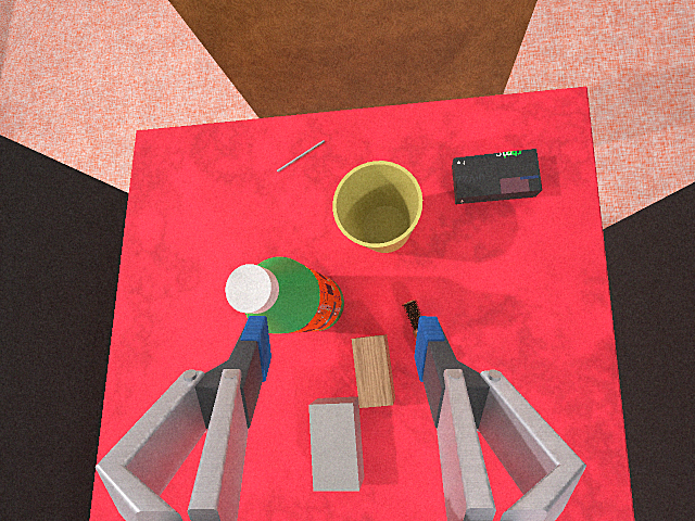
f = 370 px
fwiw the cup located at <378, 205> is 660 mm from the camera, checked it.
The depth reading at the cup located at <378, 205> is 660 mm.
